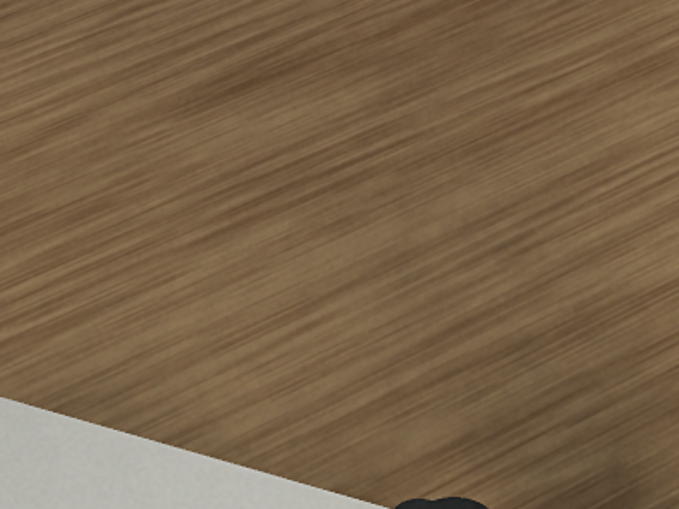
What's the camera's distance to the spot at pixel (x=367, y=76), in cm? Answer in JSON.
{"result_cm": 142}

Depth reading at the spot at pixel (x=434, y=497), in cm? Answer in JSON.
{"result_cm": 116}

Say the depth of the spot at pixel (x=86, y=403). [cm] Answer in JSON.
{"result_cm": 121}

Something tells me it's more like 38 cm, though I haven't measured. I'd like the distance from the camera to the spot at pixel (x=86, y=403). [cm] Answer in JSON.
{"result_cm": 121}

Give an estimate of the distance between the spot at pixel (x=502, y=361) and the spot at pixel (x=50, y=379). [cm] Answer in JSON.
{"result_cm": 20}

